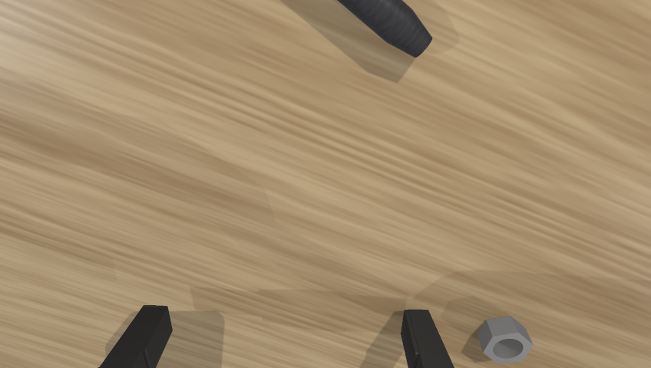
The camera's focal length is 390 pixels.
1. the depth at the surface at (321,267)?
About 11.8 centimeters
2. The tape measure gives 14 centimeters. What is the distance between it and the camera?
14 centimeters
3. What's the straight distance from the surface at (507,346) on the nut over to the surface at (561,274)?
About 3.6 centimeters
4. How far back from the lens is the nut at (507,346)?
About 14.7 centimeters
